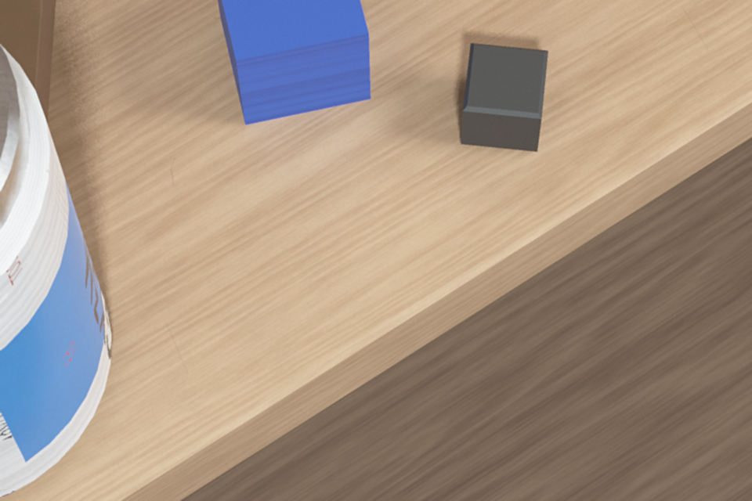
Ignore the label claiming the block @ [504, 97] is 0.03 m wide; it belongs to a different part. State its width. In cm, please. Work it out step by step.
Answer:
Depth ≈ 55.9 cm
Endpoints: (464, 93), (543, 101)
Apparent size = √((543 − 464)² + (101 − 93)²) = 79 px
Focal length ≈ 2090 px
Actual size = depth × apparent size / focal length = 55.9 × 79 / 2090 = 2.1 cm
